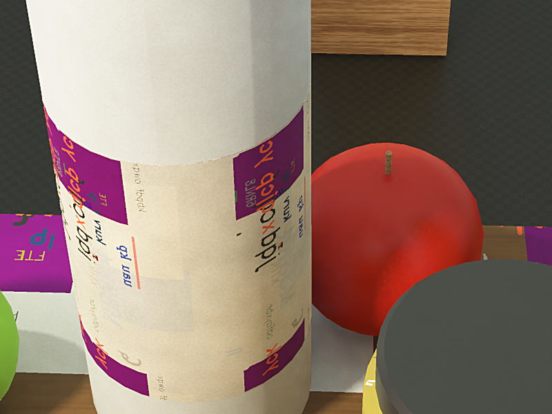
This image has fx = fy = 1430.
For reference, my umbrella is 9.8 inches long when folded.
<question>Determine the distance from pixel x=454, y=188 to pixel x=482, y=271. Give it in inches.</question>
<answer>5.9 inches</answer>
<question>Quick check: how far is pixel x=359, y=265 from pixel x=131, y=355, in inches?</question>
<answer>3.8 inches</answer>
